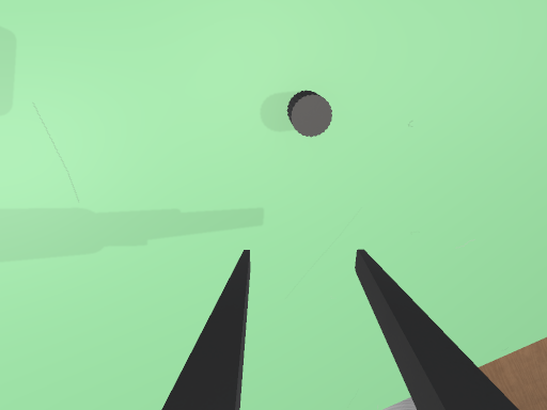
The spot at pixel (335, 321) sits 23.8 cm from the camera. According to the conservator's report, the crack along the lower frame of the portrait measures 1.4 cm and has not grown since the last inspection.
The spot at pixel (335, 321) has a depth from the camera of 23.8 cm.
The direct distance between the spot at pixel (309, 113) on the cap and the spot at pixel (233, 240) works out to 9.1 cm.
